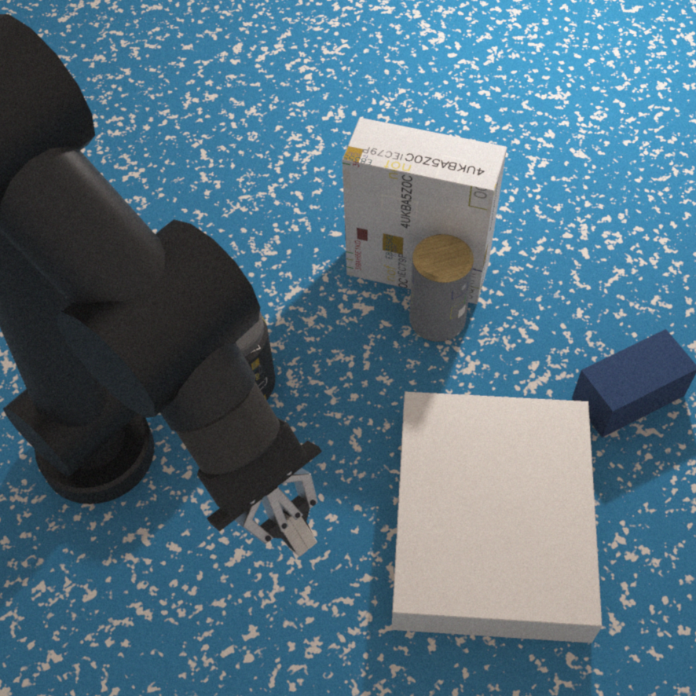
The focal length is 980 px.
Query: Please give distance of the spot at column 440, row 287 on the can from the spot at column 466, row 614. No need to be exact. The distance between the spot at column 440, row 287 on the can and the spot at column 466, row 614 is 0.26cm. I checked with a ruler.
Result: 0.26cm can't be right. It looks like about 34cm.
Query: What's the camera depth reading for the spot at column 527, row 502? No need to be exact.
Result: about 97cm
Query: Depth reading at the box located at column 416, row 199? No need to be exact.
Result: about 105cm
